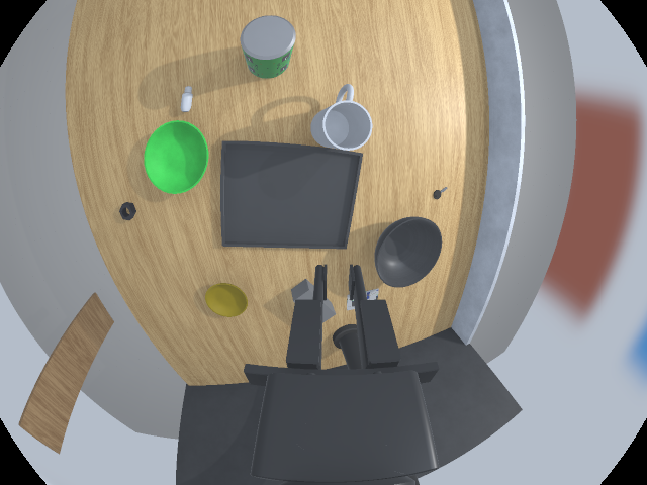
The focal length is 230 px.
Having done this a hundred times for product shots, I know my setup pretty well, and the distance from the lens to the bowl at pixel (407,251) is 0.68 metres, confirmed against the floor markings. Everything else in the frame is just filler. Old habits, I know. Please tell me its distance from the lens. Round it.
No need to estimate: it's 0.68 metres.

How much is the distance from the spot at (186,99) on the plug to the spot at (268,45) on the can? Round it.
I get 0.22 metres.

